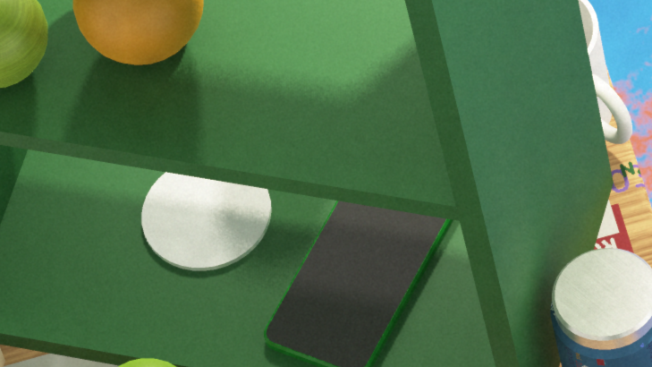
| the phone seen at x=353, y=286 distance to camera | 3.01 meters |
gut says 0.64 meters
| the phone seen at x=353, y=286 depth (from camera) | 3.01 meters |
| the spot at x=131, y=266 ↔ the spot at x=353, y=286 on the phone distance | 0.15 meters |
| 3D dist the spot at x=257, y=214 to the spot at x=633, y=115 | 1.11 meters |
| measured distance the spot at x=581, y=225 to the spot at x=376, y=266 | 0.14 meters |
